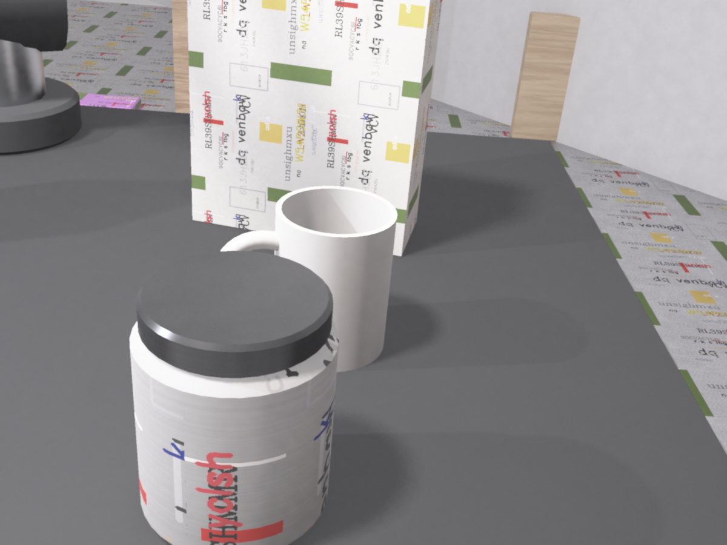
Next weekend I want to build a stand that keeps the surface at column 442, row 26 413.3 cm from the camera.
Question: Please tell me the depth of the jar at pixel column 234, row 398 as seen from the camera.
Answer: 30.3 cm

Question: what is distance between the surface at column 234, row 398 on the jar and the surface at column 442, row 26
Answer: 325.7 cm

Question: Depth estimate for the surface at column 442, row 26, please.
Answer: 336.4 cm

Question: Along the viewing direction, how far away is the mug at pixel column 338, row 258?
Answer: 43.8 cm

